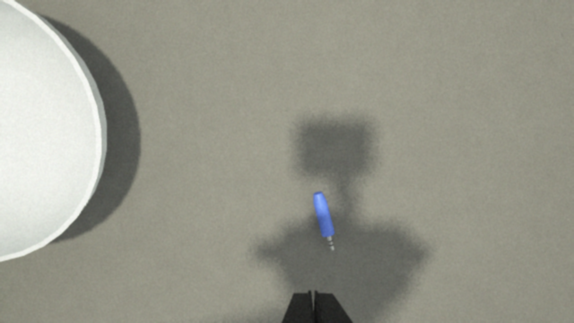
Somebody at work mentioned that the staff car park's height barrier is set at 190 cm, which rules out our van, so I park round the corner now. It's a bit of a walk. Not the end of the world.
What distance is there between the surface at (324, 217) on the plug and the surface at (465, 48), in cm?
16.3
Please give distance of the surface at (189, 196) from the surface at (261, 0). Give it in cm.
15.5
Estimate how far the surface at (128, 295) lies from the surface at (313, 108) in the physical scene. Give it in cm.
21.3
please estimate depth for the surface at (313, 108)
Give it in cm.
33
